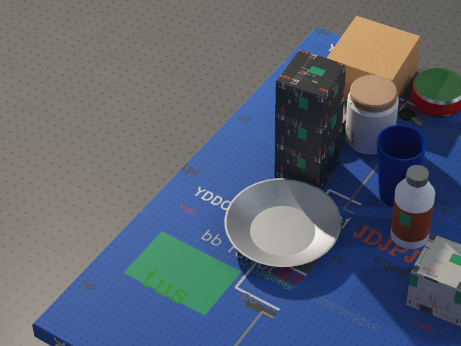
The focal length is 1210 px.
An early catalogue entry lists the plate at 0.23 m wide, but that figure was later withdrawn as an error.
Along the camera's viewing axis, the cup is 1.76 m out.
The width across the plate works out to 0.16 m.
